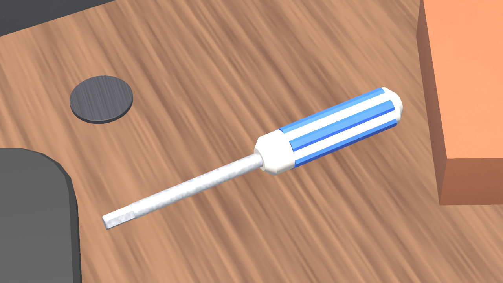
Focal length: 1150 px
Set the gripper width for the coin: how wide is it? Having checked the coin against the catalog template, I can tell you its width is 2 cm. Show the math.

Physical size = 2.0 cm (your figure)
No estimate is needed, so the answer is 2.0 cm.
